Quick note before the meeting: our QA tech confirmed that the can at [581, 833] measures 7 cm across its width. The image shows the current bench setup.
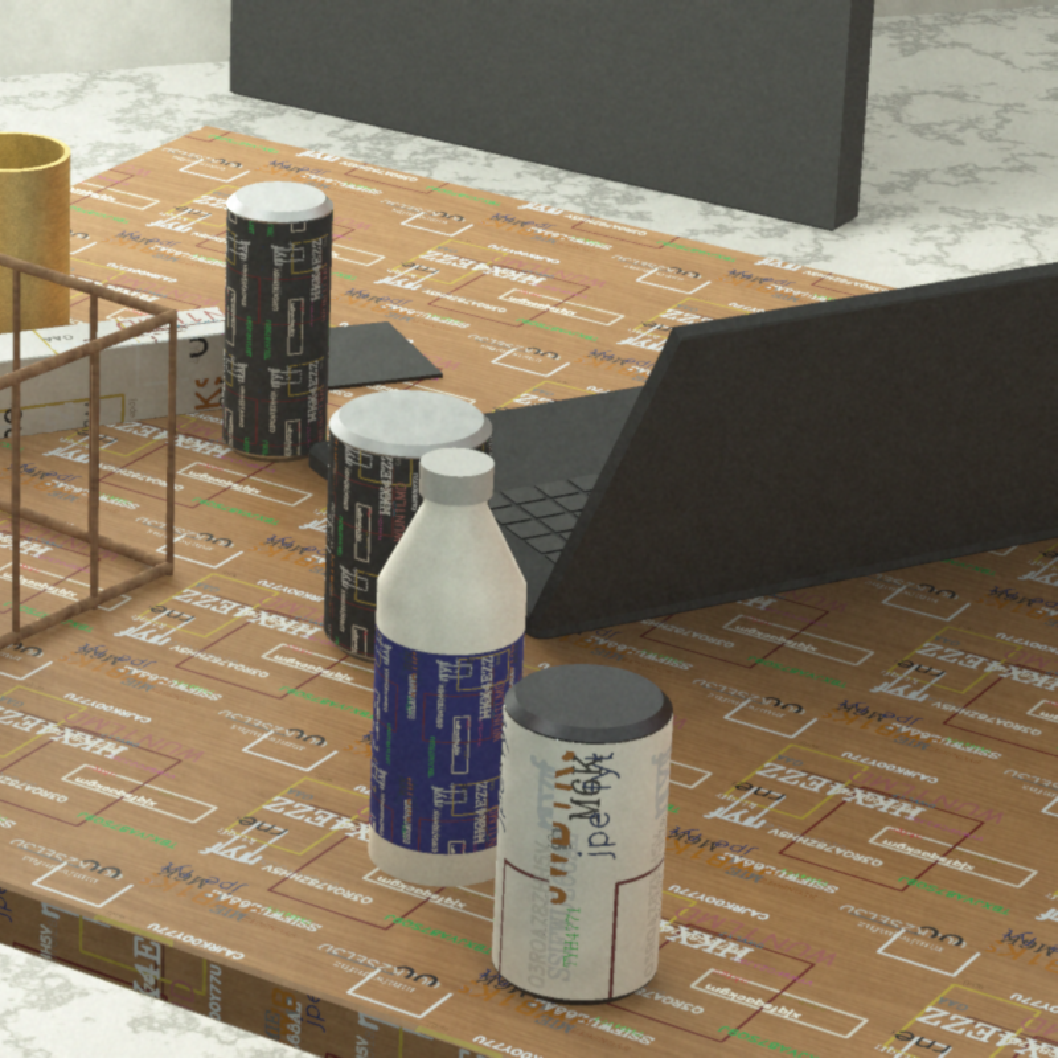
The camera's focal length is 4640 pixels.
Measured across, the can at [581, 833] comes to 7 cm.
